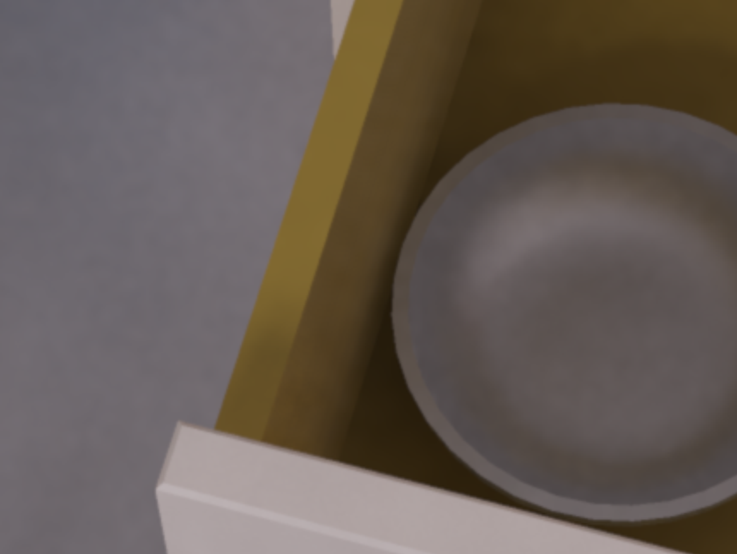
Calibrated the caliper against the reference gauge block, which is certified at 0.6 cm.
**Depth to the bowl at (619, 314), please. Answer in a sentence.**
The depth is 73.7 cm.

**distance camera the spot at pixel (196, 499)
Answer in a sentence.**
I'd estimate 60 cm.

